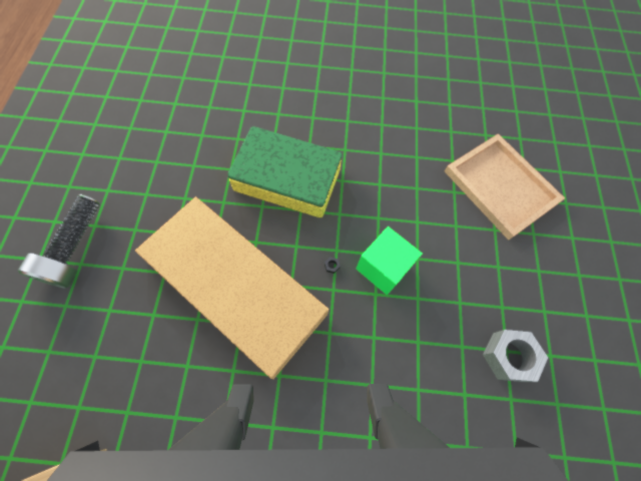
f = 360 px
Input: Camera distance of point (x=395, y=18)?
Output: 18.4 in
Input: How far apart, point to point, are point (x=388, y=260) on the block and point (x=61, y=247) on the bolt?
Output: 11 in
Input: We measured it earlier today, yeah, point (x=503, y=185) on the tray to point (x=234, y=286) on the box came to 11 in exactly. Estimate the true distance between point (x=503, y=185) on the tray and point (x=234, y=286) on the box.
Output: 11 in
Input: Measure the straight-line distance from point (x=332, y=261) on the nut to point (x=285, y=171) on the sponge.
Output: 3.6 in
